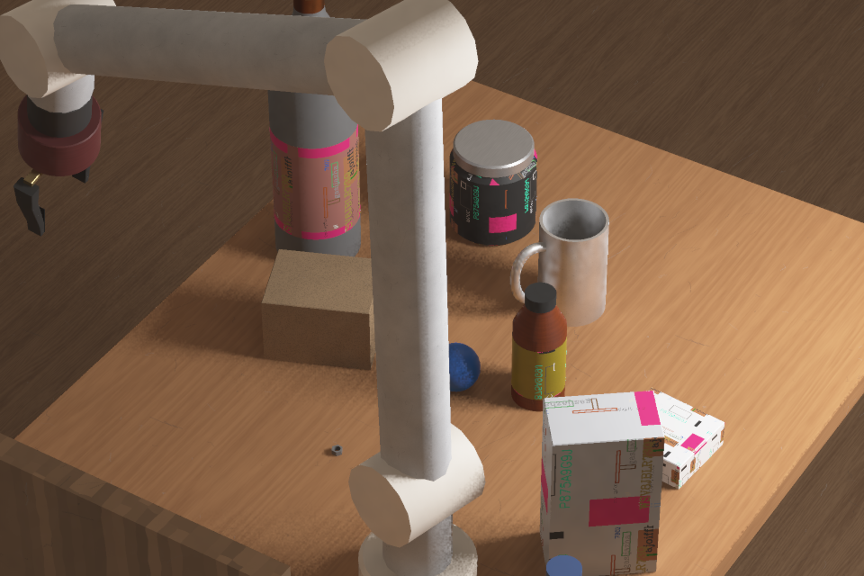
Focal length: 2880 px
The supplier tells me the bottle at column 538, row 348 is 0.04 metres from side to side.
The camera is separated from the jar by 2.31 metres.
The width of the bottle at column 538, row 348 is 0.04 metres.
